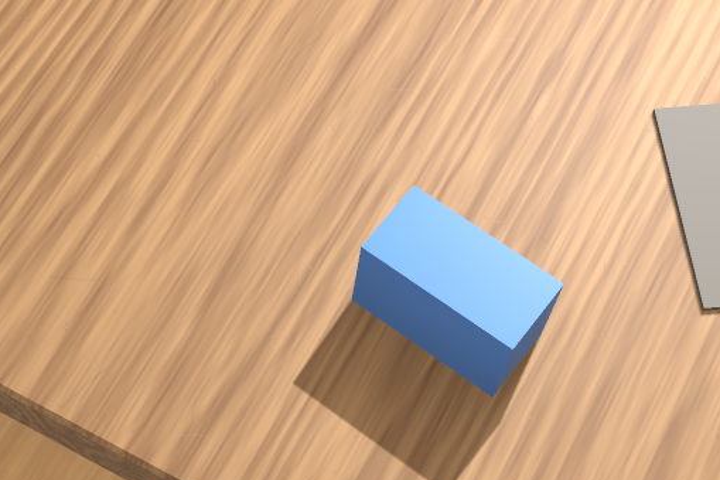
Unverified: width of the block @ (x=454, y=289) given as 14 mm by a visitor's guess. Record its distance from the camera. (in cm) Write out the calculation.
Actual size ≈ 6.8 cm
Edges: (373, 233), (532, 343)
Size in the image = √((532 - 373)² + (343 - 233)²) = 193 px
Focal length ≈ 1500 px
Depth = focal length × actual size / size in the image = 1500 × 6.8 / 193 = 52.8 cm
